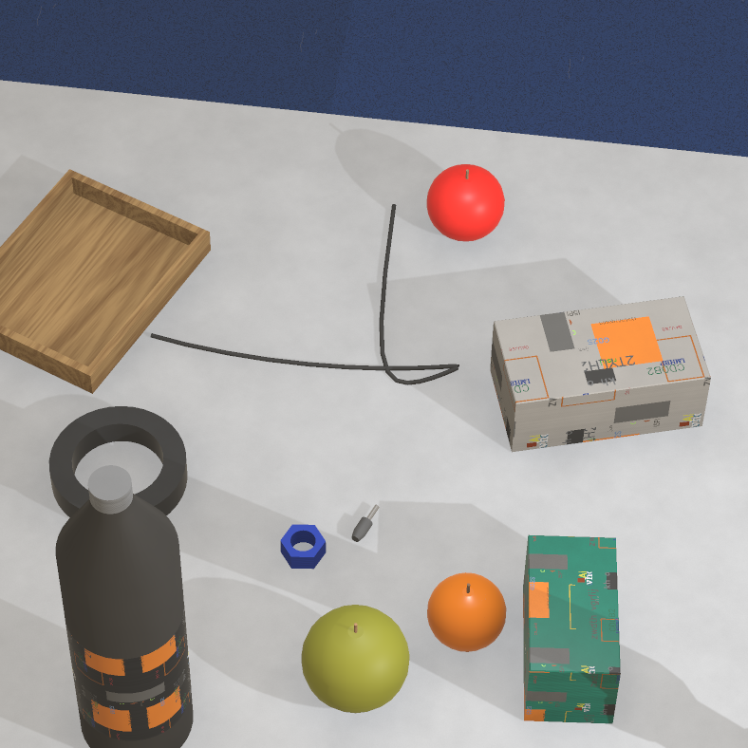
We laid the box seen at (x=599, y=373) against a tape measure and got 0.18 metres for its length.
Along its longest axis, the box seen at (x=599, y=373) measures 0.18 metres.
